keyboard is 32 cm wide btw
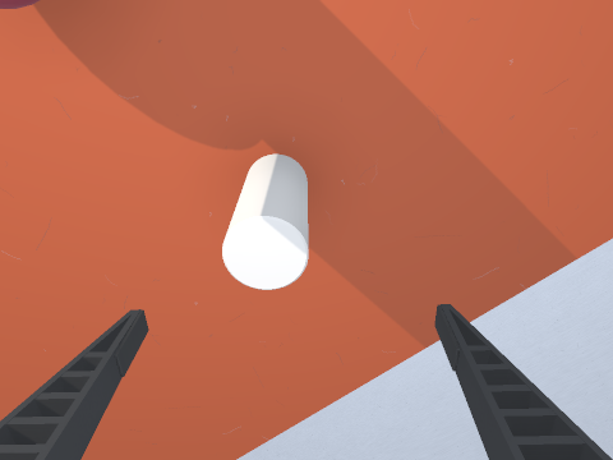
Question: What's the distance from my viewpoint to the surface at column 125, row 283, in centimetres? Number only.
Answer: 24.9

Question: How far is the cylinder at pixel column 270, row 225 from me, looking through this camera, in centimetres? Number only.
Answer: 14.8

